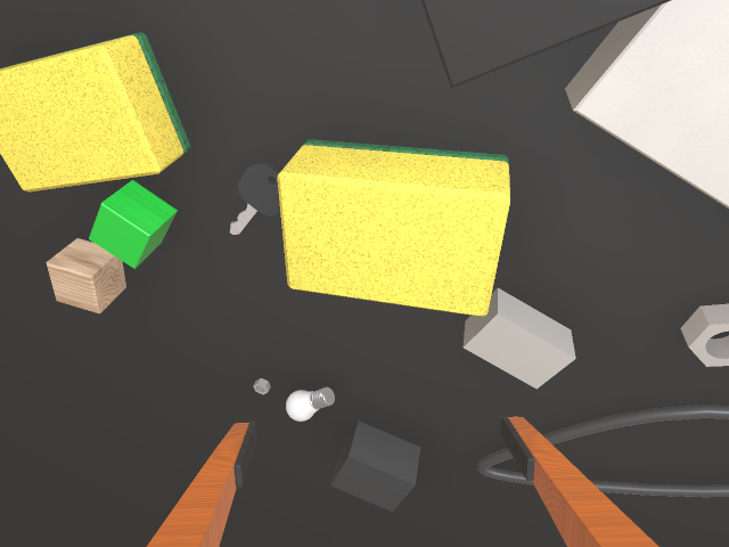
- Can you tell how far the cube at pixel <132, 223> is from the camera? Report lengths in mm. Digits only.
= 247
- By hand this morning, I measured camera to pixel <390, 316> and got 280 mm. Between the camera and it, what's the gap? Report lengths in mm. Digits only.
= 280
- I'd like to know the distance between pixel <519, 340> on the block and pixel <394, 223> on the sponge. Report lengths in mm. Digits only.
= 92
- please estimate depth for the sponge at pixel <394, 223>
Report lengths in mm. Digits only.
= 200
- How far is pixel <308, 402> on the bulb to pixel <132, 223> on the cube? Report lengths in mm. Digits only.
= 151
